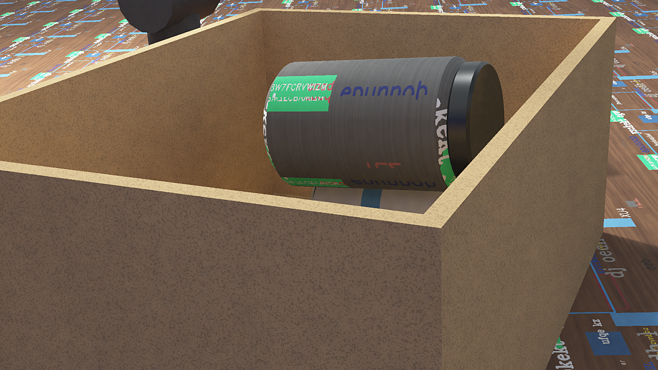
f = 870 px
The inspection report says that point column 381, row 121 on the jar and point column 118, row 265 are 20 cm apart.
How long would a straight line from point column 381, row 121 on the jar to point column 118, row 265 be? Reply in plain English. Straight line: 20 cm.
